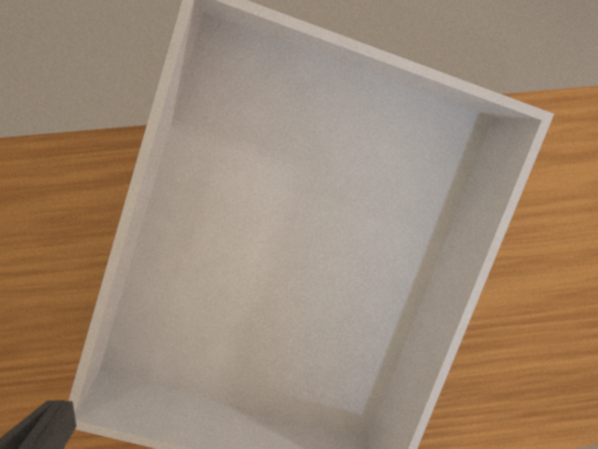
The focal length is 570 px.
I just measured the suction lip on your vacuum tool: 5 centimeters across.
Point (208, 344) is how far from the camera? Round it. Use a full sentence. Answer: The range from the camera to point (208, 344) is 32 centimeters.
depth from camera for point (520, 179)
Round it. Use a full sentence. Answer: In camera coordinates, point (520, 179) has a depth of 26 centimeters.
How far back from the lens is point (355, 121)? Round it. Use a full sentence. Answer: The camera is separated from point (355, 121) by 30 centimeters.
